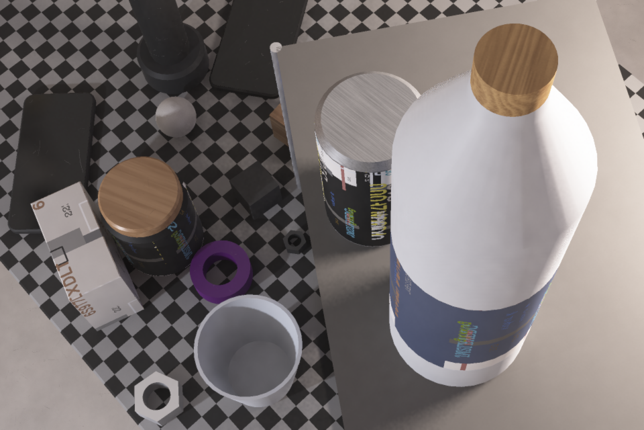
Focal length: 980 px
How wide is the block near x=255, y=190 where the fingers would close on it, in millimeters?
38
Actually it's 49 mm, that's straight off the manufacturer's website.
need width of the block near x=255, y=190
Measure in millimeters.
49
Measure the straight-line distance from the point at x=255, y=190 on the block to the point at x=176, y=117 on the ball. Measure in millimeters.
142
